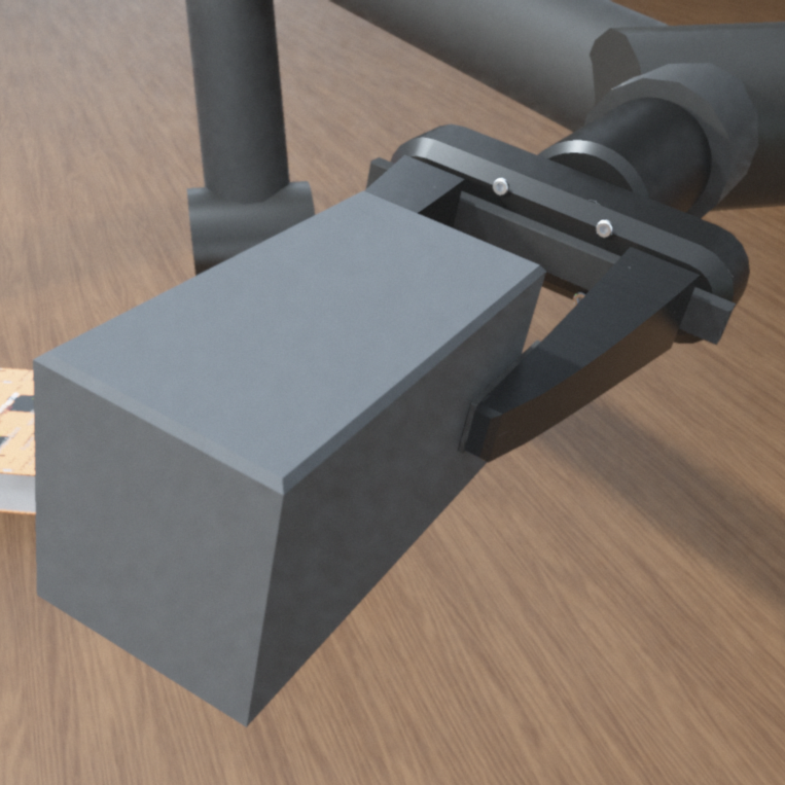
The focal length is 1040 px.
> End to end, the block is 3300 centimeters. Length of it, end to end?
3300 centimeters can't be right. It looks like about 11.4 centimeters.
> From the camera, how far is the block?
16.1 centimeters
